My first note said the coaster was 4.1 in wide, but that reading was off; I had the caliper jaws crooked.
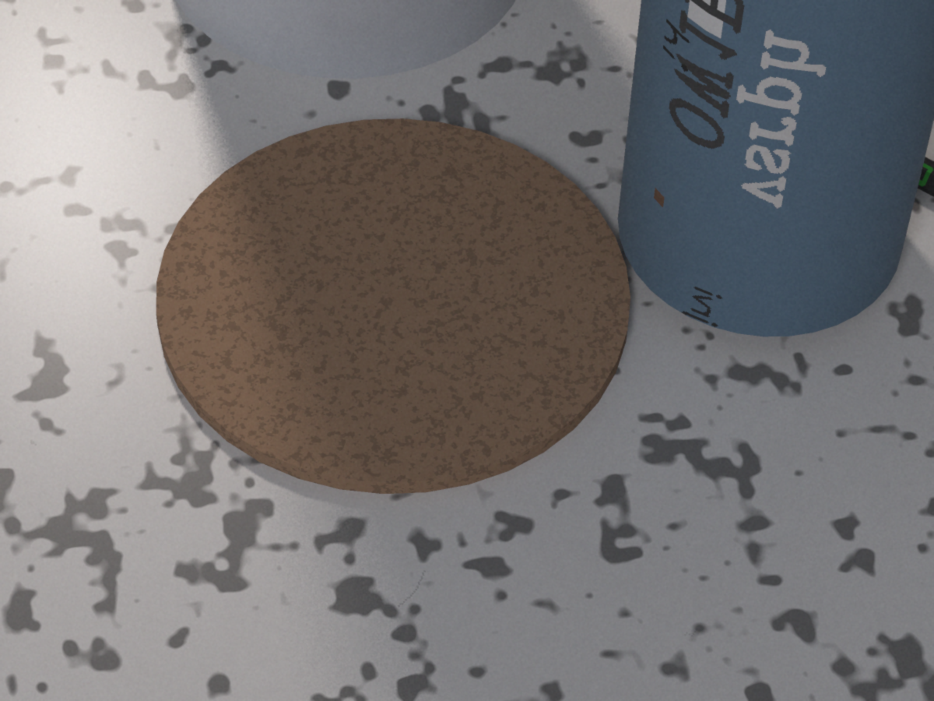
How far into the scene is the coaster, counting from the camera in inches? 21
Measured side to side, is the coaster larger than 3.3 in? Yes.
